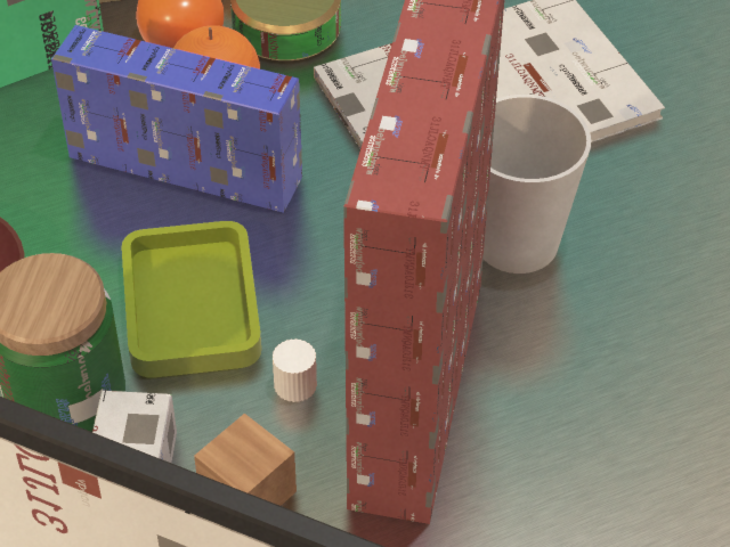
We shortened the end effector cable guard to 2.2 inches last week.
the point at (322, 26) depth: 50 inches.
